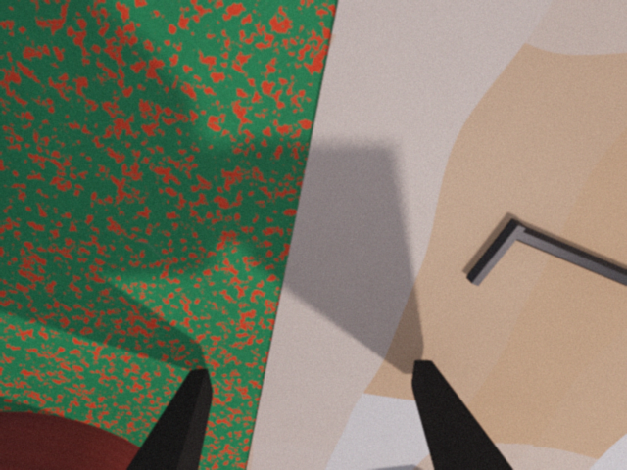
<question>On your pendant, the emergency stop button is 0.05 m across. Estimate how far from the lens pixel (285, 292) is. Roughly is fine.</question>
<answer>0.11 m</answer>
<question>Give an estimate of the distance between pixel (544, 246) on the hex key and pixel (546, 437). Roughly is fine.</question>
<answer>0.09 m</answer>
